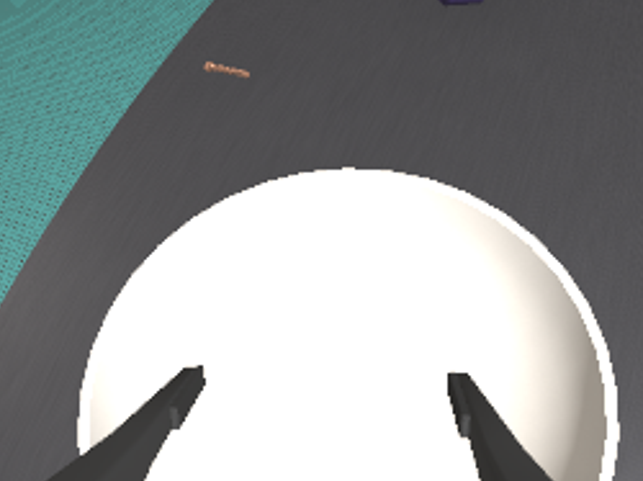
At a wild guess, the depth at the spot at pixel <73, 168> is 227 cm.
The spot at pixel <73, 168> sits 111 cm from the camera.
